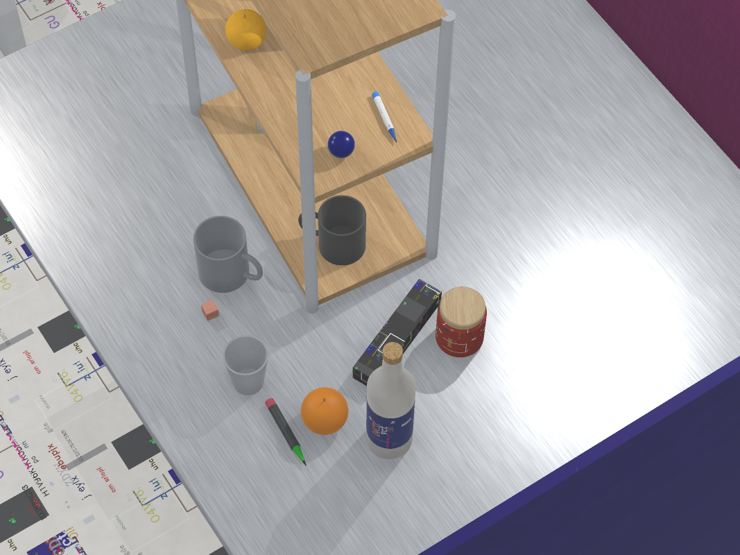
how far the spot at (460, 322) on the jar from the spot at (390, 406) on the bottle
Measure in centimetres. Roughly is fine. 24 centimetres
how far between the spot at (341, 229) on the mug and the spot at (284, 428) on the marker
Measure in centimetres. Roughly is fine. 39 centimetres
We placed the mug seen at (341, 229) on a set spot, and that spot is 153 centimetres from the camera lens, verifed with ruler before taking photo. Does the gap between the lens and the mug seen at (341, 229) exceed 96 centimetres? yep
